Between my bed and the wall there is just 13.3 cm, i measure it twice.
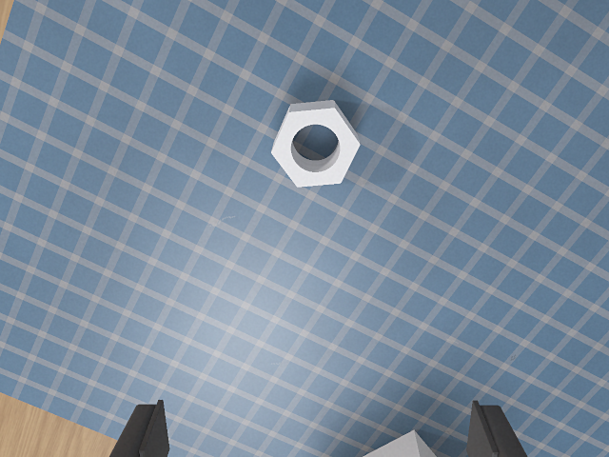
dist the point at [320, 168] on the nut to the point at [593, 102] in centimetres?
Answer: 9.6 cm
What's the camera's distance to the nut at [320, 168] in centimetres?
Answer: 19.4 cm
